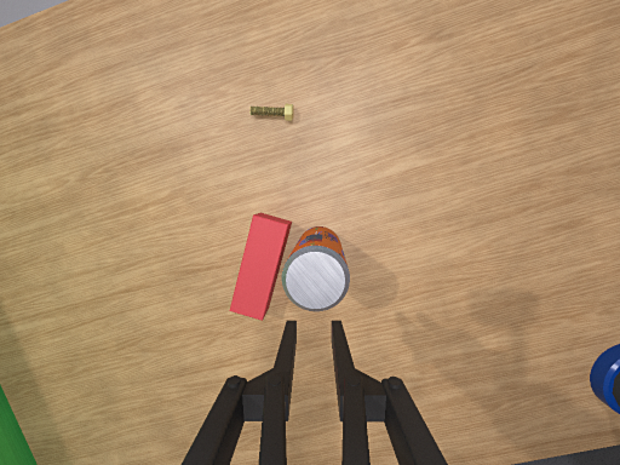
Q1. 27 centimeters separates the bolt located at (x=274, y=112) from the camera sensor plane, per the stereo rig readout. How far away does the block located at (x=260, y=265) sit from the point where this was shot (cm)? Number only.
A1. 26.8

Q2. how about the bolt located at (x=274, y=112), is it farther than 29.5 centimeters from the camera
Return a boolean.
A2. False

